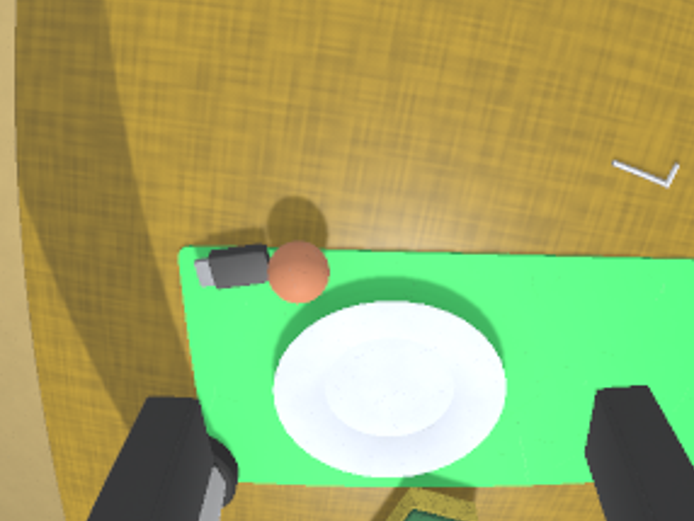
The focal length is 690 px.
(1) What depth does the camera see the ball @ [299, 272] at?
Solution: 0.418 m
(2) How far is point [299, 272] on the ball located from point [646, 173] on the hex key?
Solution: 0.233 m
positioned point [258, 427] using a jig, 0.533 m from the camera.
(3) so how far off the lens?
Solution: 0.533 m
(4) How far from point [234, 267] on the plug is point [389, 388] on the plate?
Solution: 0.15 m
